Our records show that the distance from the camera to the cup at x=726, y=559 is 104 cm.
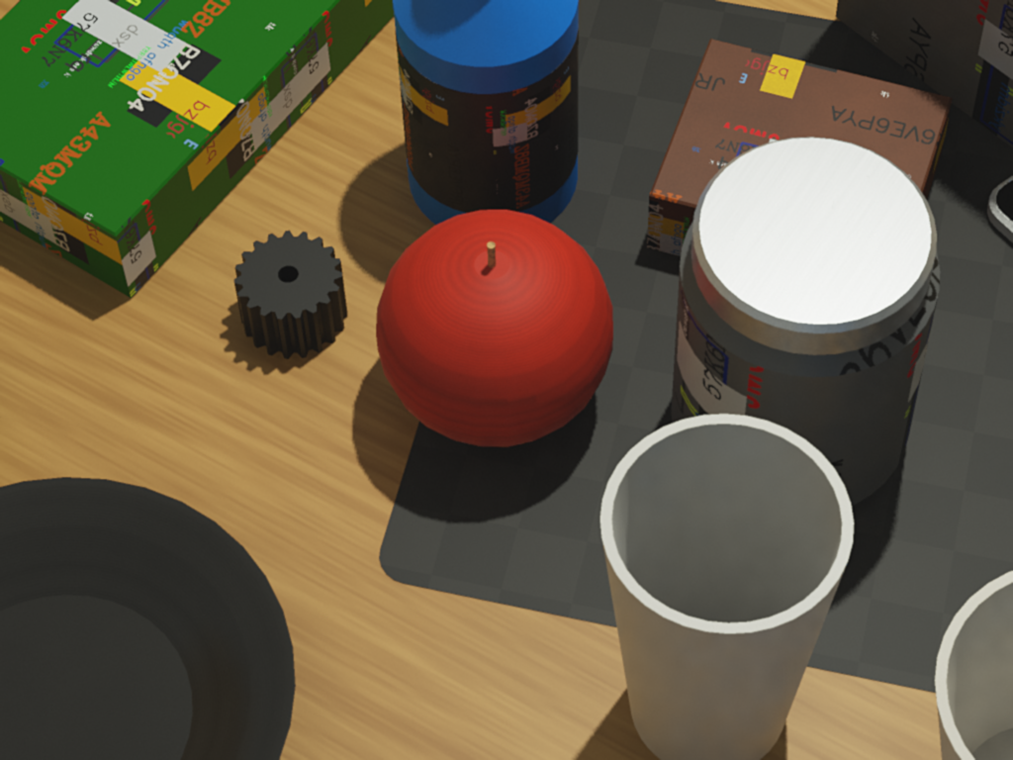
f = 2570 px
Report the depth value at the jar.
Around 101 cm.
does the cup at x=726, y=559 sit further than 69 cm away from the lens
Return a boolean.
True
